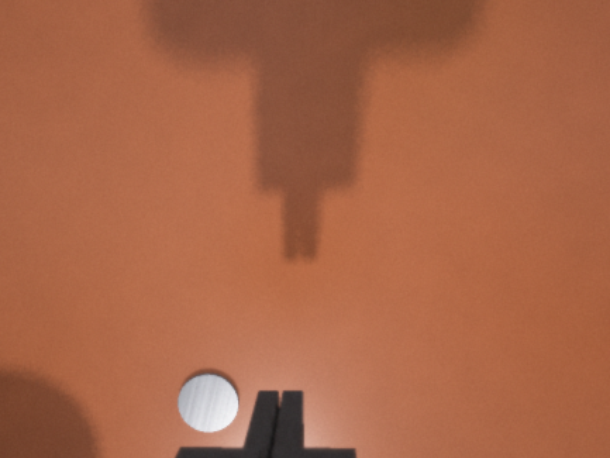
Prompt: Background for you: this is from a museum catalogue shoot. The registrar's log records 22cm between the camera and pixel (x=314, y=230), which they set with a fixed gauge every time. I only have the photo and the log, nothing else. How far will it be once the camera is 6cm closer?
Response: It works out to 16cm.

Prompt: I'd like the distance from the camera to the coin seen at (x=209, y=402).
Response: It's 22.8cm away.

